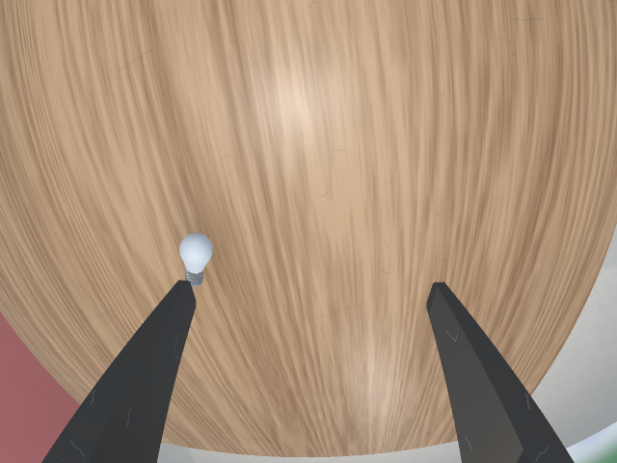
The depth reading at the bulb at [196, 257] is 19 centimetres.
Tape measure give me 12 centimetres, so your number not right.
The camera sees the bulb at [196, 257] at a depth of 12 centimetres.
